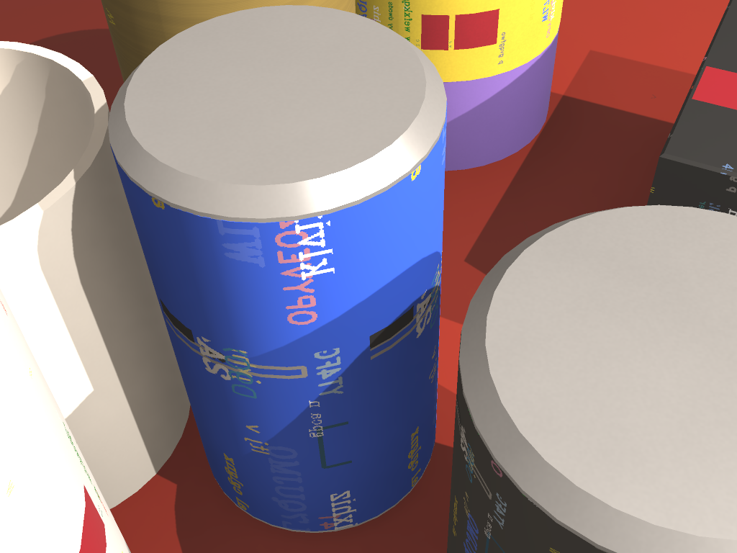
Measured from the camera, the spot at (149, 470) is 255 mm away.
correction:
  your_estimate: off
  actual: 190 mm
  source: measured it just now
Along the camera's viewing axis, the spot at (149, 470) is 190 mm out.
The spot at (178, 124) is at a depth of 126 mm.
